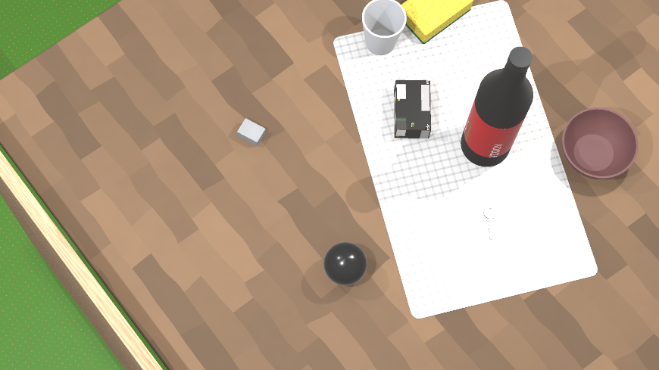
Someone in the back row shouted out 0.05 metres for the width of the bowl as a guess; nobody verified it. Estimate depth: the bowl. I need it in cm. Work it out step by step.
True size ≈ 11.0 cm
Edges: (562, 143), (637, 143)
Apparent size = 637 - 562 = 75 px
Focal length ≈ 1250 px
Depth = focal length × true size / apparent size = 1250 × 11.0 / 75 = 183.3 cm
